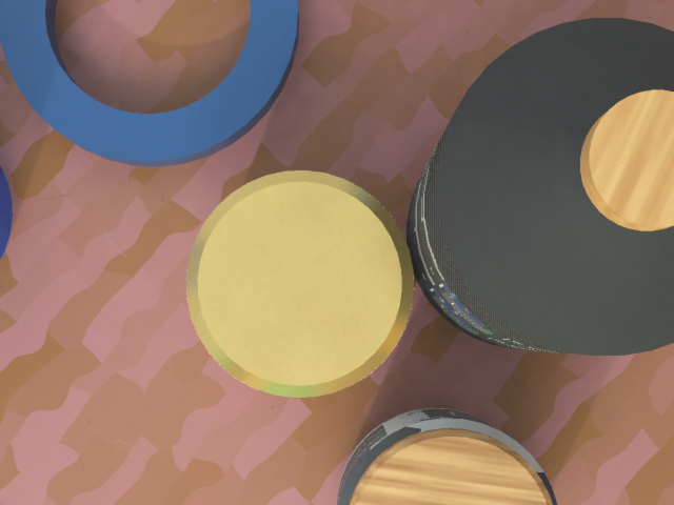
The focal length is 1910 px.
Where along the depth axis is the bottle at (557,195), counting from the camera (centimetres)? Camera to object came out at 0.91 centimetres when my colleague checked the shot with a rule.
I think there's been a mix-up: it looks like 44.7 centimetres, not 0.91 centimetres.
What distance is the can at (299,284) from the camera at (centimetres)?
61.6 centimetres
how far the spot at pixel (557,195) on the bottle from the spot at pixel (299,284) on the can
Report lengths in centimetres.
18.2 centimetres
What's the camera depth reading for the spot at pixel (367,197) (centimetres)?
61.9 centimetres
